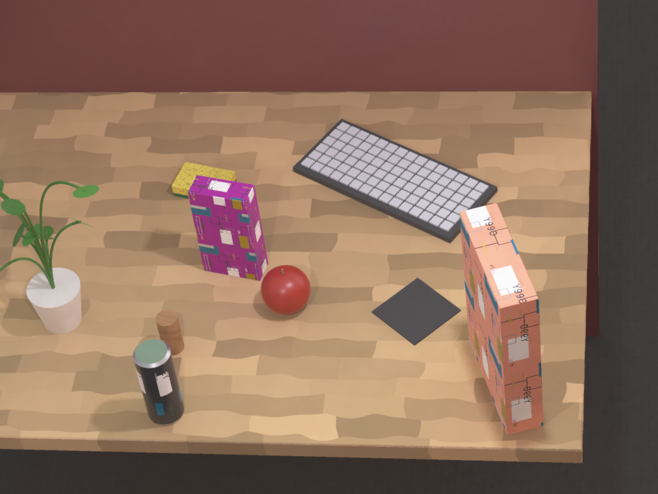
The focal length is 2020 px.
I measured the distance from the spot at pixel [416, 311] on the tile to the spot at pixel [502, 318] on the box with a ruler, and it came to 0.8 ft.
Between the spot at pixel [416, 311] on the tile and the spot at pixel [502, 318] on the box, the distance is 0.8 ft.
